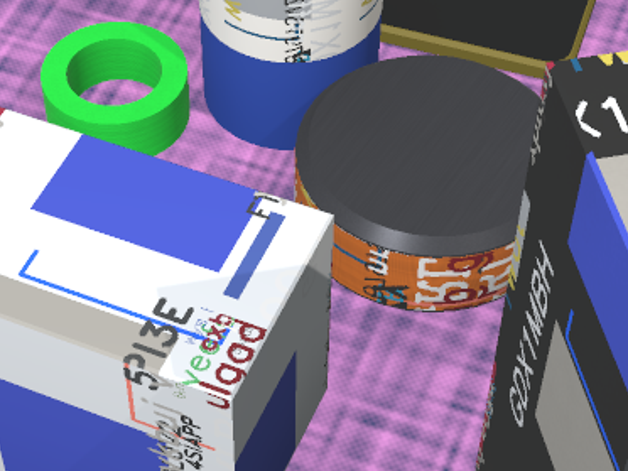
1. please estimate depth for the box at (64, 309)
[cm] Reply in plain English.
The box at (64, 309) sits about 40.6 centimeters away.
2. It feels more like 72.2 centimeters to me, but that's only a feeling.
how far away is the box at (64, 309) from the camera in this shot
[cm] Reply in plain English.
The box at (64, 309) sits about 40.6 centimeters away.
